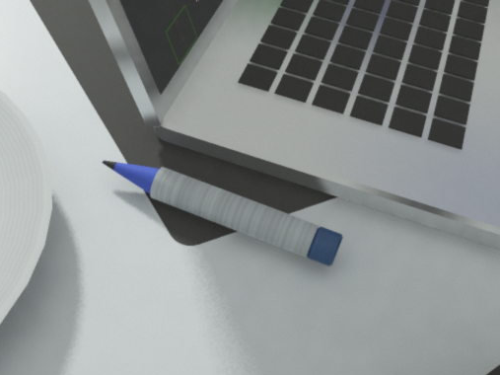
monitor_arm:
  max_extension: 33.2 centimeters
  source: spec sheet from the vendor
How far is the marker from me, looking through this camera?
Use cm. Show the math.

Physical span ≈ 10.9 cm
Edge pixels: (102, 160), (336, 250)
Span in pixels = √((336 - 102)² + (250 - 160)²) = 251 px
Focal length ≈ 690 px
Depth = focal length · physical span / span in pixels = 690 · 10.9 / 251 = 30.0 cm
